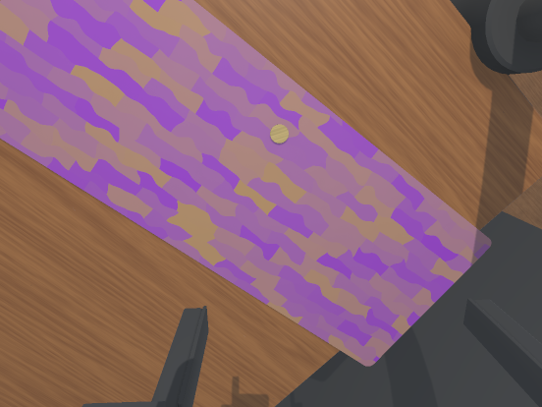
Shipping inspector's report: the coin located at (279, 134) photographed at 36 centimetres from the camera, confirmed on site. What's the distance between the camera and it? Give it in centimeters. 36
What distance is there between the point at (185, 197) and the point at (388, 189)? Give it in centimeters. 23.6
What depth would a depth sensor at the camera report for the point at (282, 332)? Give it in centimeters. 44.6
